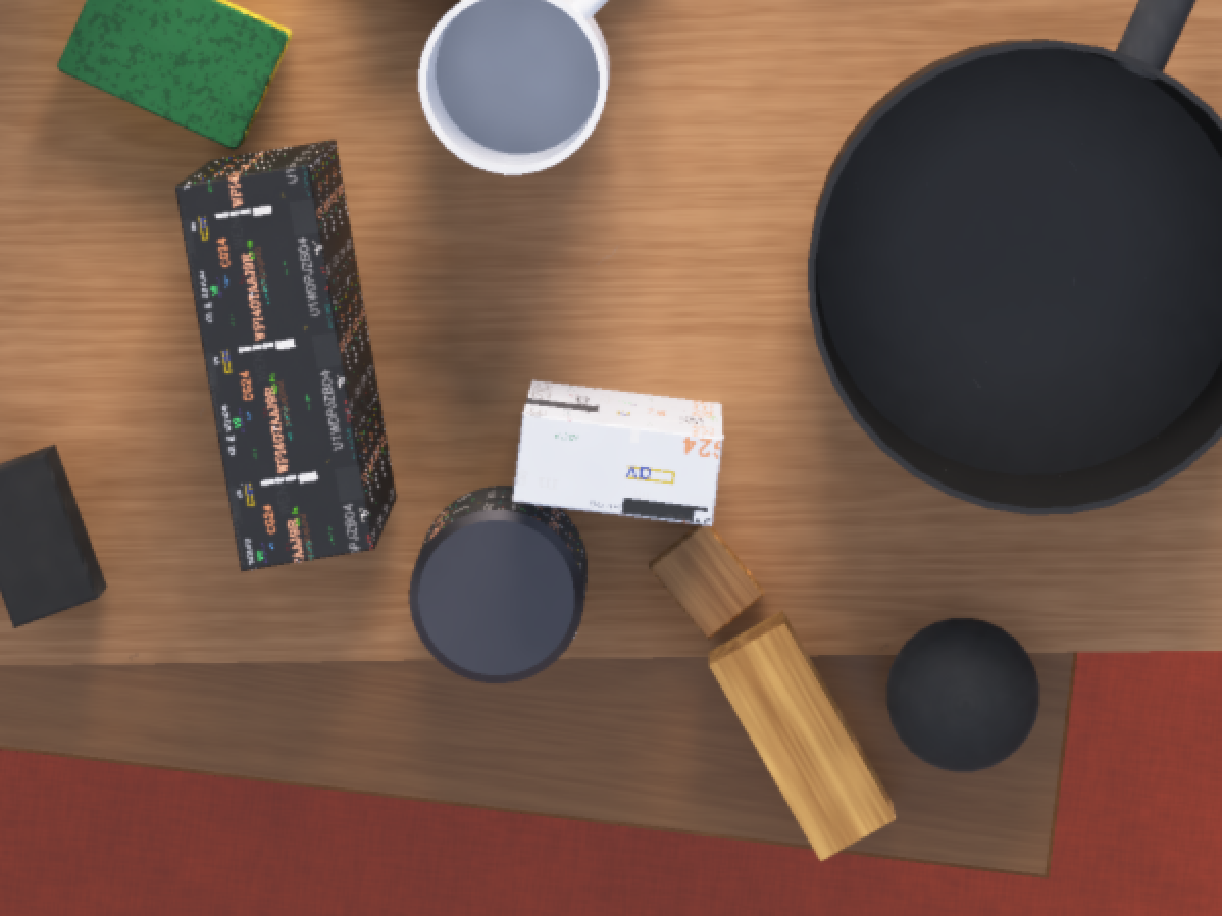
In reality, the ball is 0.07 meters wide.
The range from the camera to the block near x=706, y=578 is 2.93 meters.
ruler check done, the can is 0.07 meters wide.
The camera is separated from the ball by 2.76 meters.
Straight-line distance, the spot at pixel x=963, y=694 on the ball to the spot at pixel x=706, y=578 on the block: 0.12 meters.
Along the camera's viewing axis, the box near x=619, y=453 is 2.66 meters out.
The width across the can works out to 0.07 meters.
